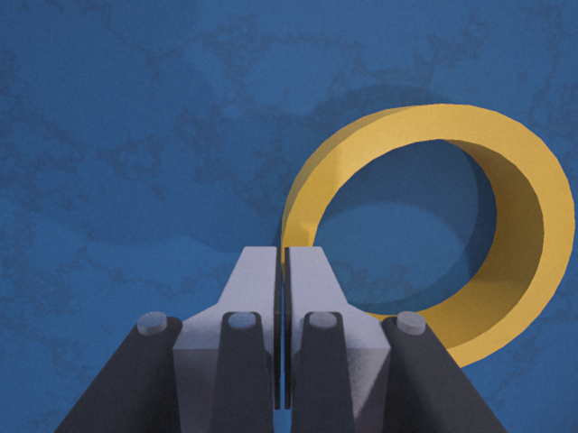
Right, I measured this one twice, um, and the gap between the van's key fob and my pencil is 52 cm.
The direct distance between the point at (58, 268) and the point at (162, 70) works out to 8.8 cm.
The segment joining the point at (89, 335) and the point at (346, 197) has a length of 12.3 cm.
